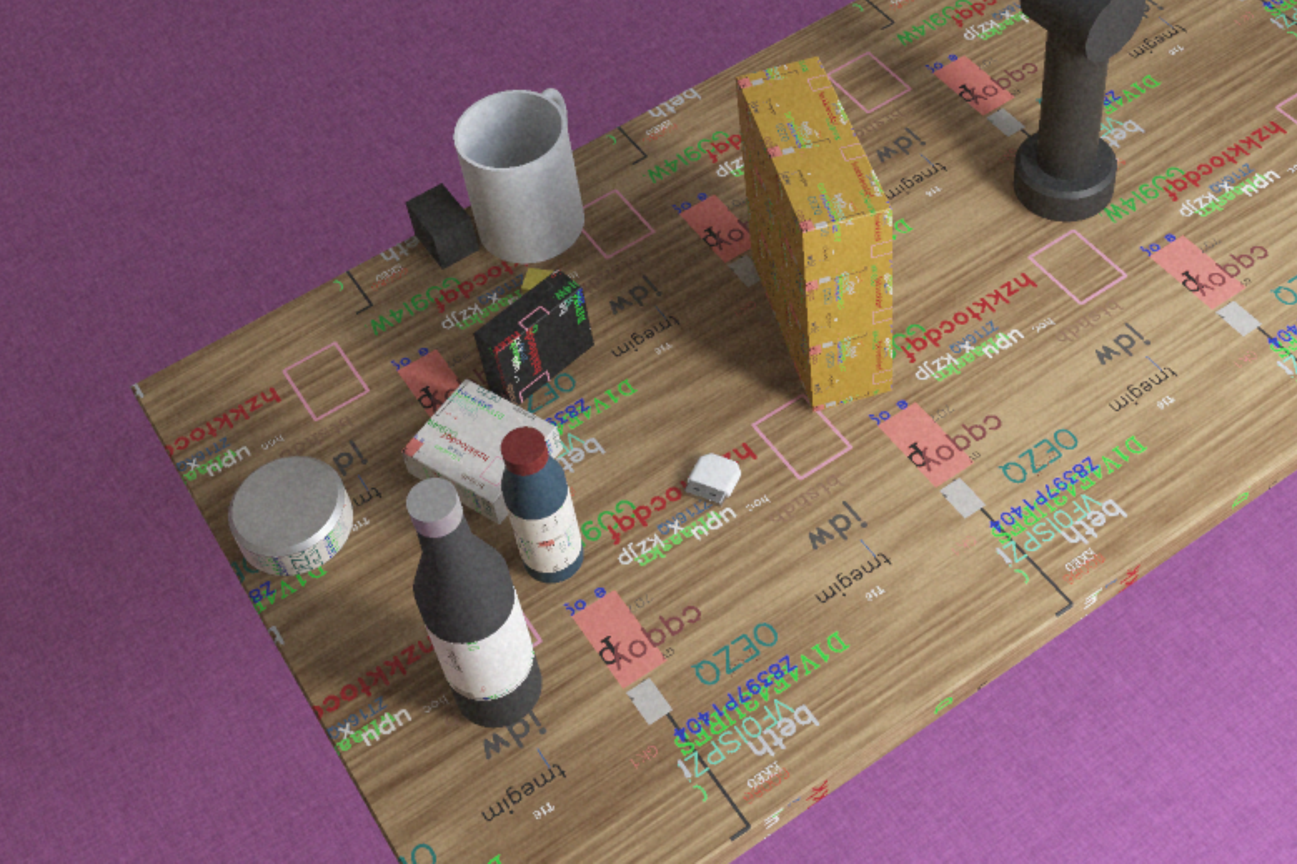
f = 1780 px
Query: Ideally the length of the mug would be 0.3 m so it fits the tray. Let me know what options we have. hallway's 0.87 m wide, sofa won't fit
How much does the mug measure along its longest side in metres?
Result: 0.138
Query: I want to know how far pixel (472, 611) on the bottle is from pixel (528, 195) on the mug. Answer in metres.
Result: 0.407
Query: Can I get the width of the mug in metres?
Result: 0.085
